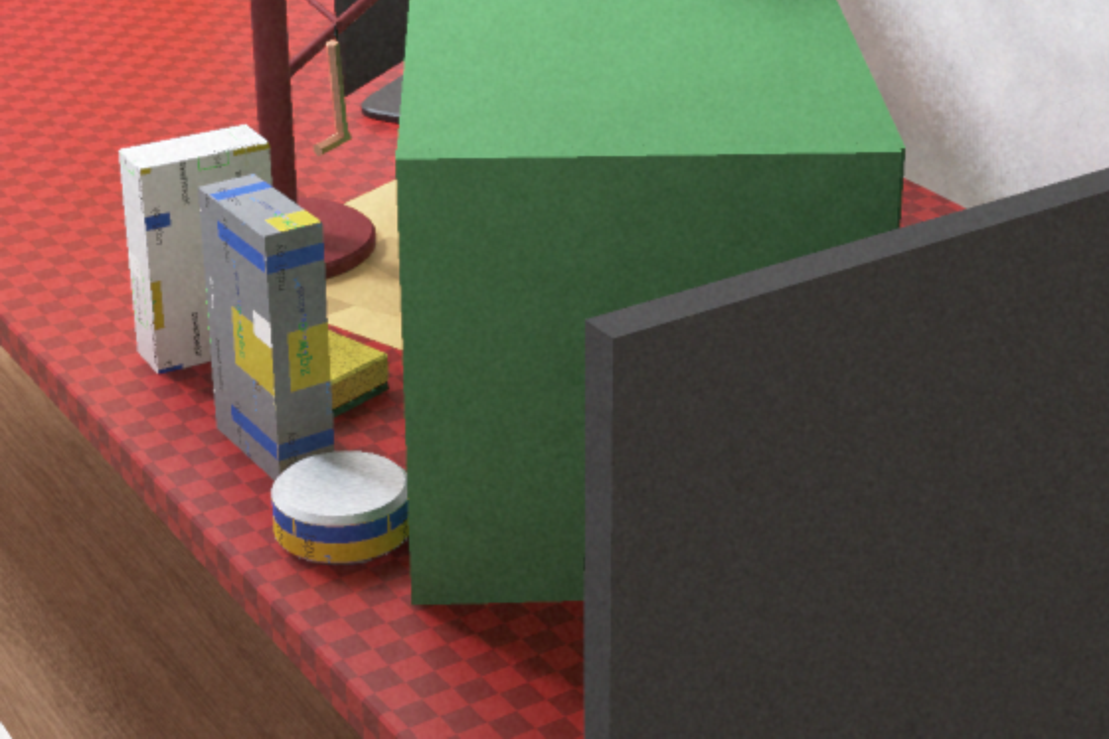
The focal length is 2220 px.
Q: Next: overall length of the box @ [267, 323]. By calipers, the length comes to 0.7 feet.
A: 0.7 feet.
